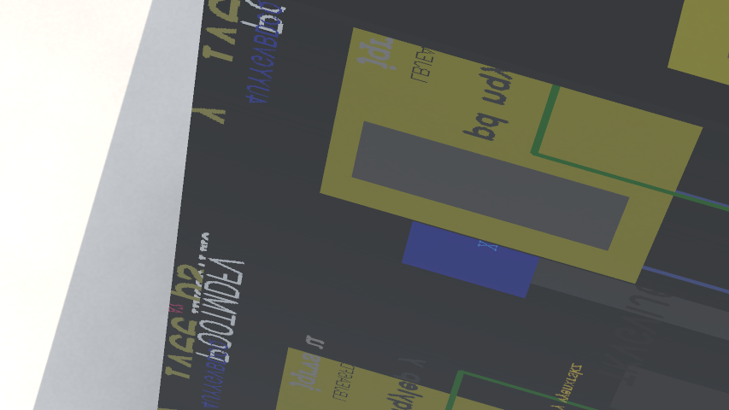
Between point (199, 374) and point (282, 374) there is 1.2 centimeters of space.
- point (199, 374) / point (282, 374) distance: 1.2 centimeters.
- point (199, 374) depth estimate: 36.1 centimeters.
